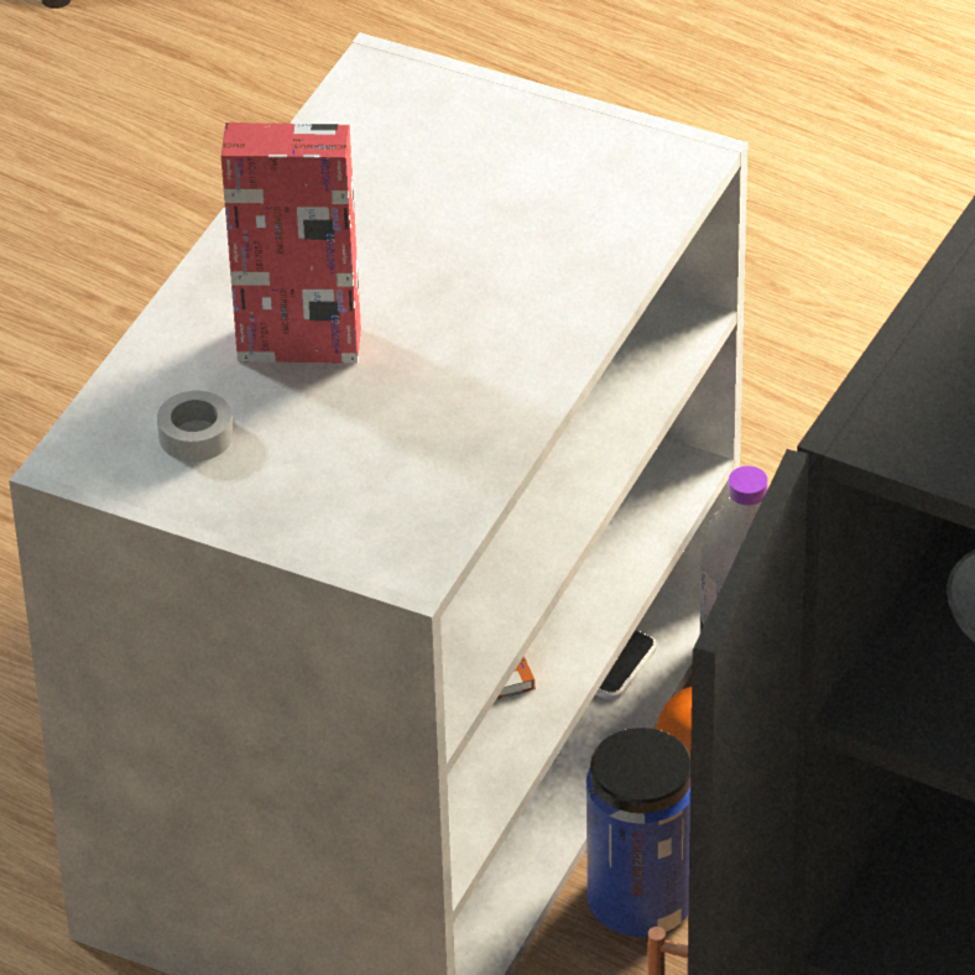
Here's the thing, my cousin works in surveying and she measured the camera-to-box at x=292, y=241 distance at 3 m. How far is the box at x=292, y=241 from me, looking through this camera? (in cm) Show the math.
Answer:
Distance from the camera ≈ 300.0 cm (as stated)
No estimate is needed, so the answer is 300.0 cm.
